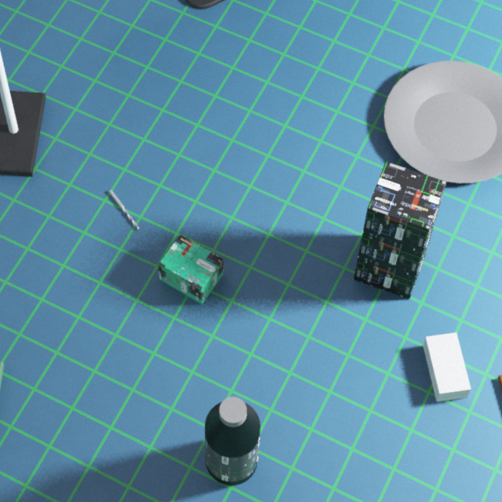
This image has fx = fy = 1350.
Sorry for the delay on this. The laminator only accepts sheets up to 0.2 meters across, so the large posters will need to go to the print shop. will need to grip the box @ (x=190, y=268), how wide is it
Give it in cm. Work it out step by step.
Distance ~ 172.2 cm
Opposite edges: (166, 254), (216, 283)
Size in the image = sqrt((216 - 166)**2 + (283 - 254)**2) = 58 px
Actual size = distance * size in the image / focal length = 172.2 * 58 / 1350 = 7.4 cm
